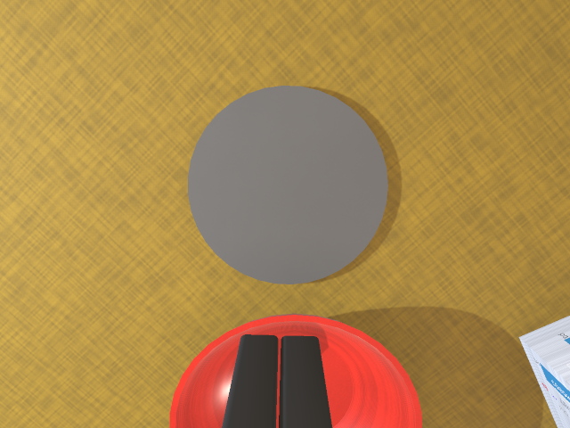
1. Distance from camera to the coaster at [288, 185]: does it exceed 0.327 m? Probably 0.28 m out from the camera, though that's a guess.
no
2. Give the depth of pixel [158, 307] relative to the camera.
0.225 m
